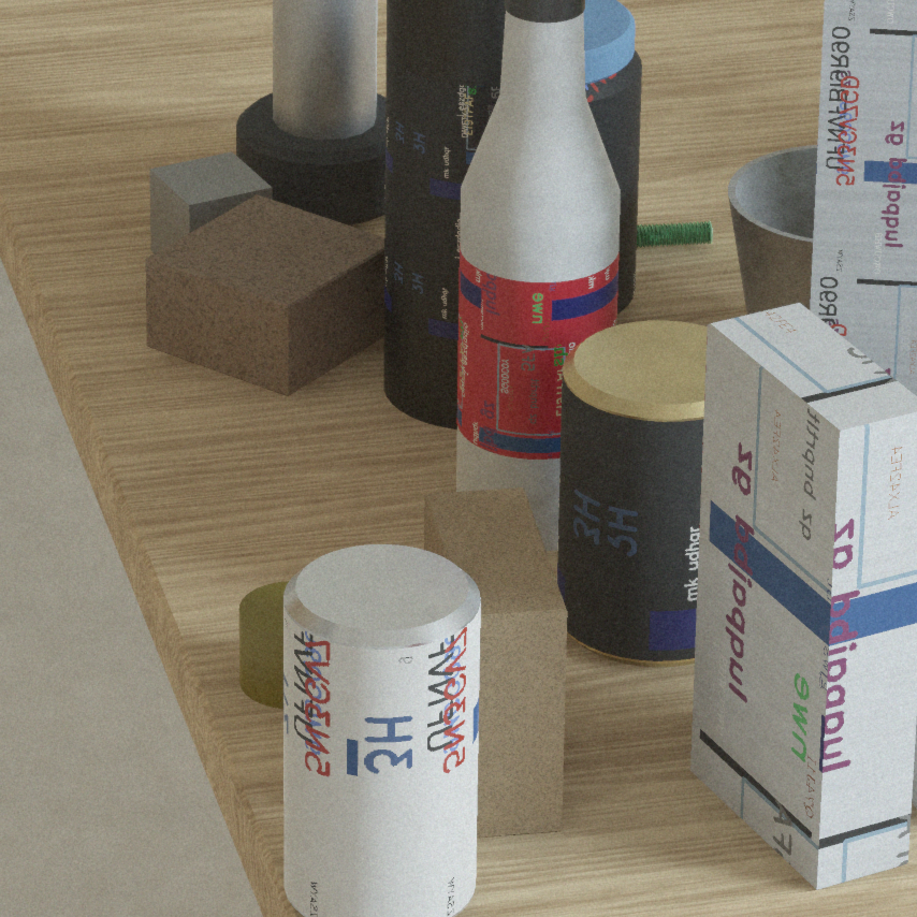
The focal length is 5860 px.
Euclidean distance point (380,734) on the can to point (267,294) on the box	0.41 meters
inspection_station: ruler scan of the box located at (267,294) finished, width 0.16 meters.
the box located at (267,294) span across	0.16 meters
